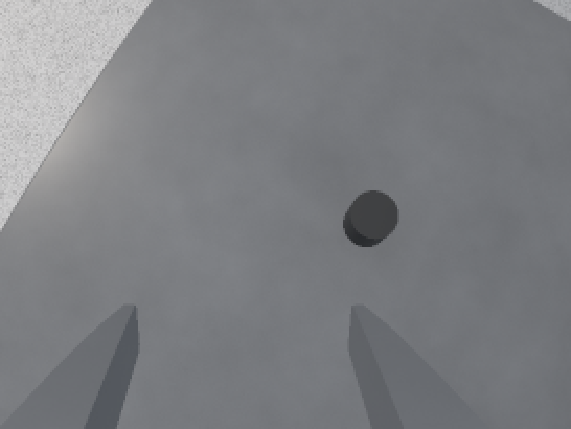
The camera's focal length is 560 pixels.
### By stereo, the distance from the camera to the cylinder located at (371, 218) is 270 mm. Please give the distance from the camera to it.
That's 270 mm.

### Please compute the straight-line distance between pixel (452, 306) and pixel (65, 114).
It comes to 1036 mm.

